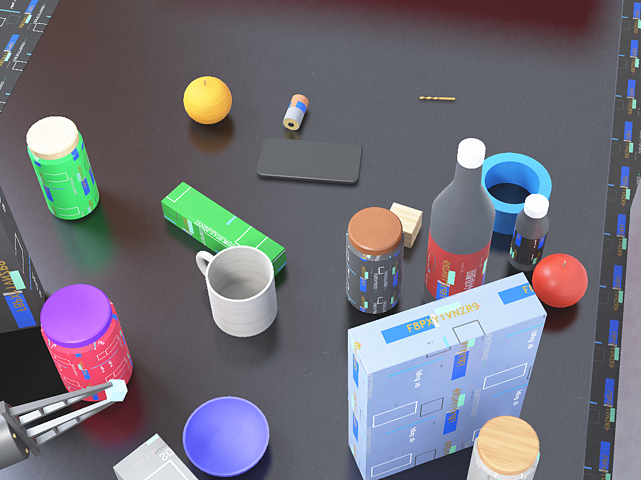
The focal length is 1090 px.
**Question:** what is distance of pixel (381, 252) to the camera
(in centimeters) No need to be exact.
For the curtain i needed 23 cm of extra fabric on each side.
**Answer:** 133 cm

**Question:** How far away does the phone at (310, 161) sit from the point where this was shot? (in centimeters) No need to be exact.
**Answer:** 158 cm

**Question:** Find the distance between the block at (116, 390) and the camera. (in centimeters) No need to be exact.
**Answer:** 118 cm

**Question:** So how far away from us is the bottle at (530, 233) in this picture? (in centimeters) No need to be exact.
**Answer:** 140 cm

